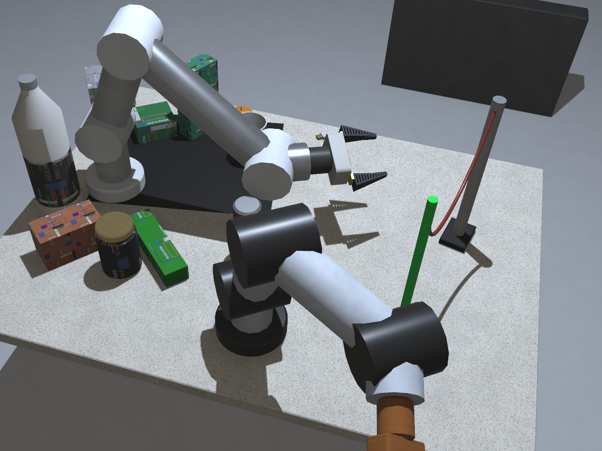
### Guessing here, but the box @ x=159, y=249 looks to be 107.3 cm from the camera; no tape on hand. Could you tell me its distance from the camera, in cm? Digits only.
128.5

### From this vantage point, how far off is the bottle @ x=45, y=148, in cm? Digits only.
124

